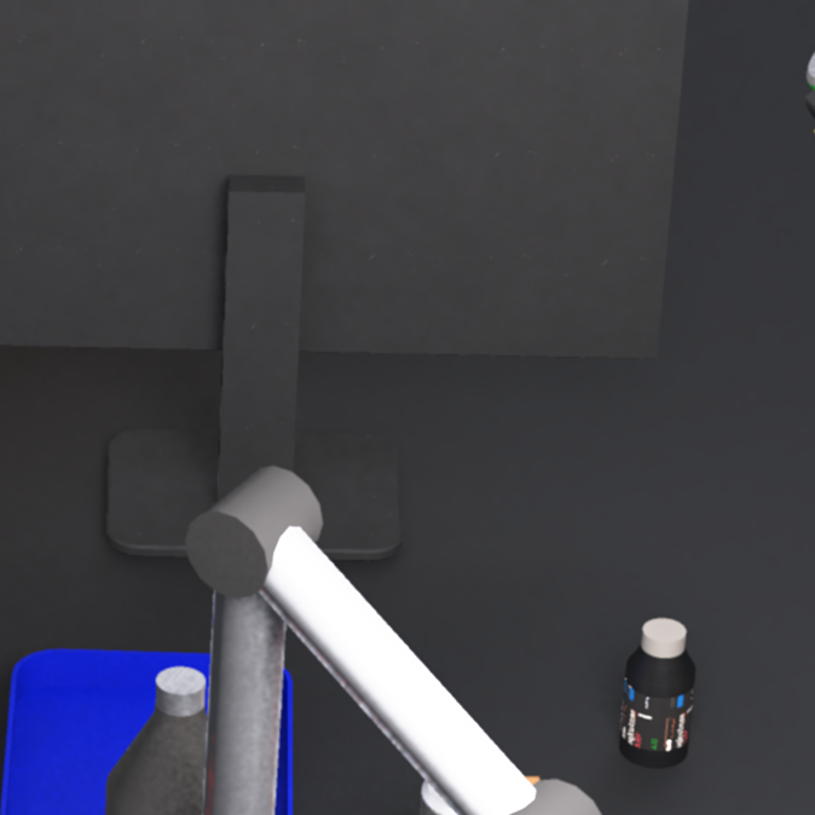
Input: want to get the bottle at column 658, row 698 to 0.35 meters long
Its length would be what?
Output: My estimate is 0.11 meters.
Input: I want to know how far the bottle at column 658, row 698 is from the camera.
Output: It's about 3.57 meters away.
